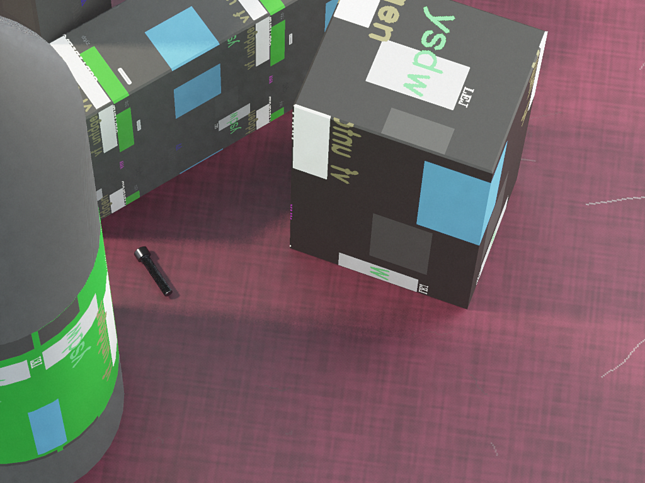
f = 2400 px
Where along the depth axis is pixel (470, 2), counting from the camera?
105.8 centimeters
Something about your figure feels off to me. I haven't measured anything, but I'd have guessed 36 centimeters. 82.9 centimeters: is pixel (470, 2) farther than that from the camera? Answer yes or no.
Yes
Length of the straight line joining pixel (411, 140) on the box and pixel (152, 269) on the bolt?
15.7 centimeters
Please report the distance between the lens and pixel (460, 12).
91 centimeters
